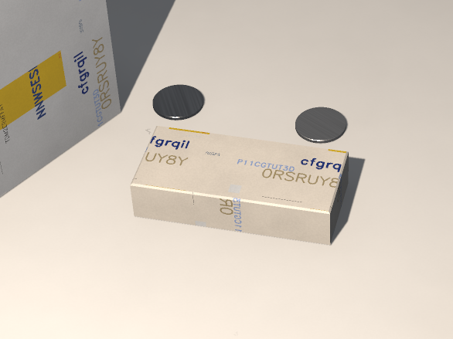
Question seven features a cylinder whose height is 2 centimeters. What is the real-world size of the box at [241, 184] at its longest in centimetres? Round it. Roughly 9 centimeters.
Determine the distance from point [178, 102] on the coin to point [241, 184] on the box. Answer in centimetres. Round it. roughly 9 centimeters
